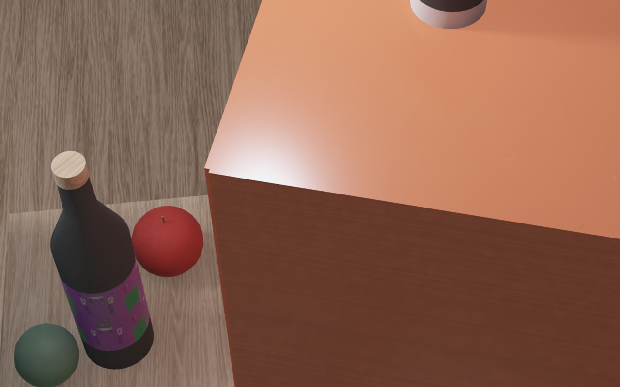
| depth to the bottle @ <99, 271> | 1058 mm |
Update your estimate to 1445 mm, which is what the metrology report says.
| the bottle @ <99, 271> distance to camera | 1445 mm |
